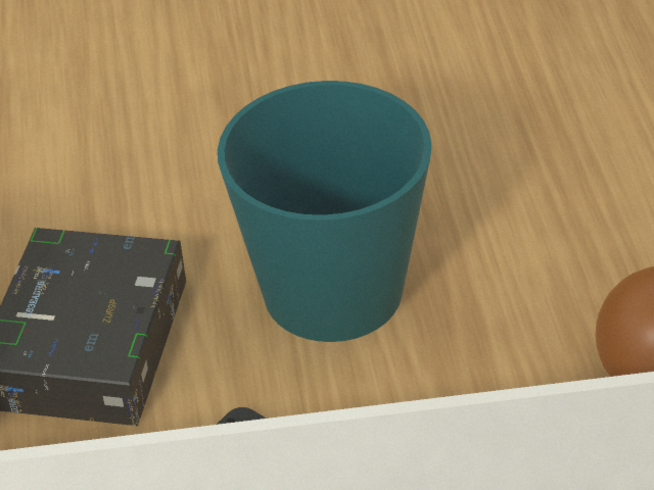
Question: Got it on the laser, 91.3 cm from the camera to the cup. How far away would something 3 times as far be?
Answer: 273.9 cm

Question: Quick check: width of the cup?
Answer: Approx. 9.8 cm

